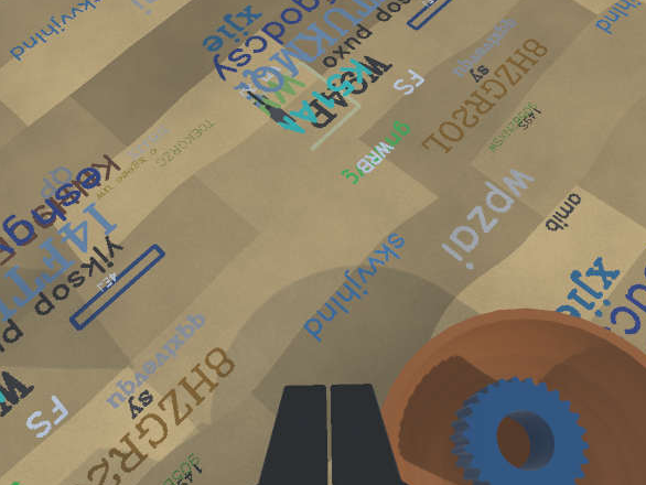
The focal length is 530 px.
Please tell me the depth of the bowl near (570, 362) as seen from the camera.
15.2 centimetres
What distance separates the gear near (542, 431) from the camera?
13.9 centimetres
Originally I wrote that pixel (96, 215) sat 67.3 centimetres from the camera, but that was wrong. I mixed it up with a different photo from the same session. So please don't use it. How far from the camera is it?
19.2 centimetres
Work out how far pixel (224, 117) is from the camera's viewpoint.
20.7 centimetres
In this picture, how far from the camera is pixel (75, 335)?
17.5 centimetres
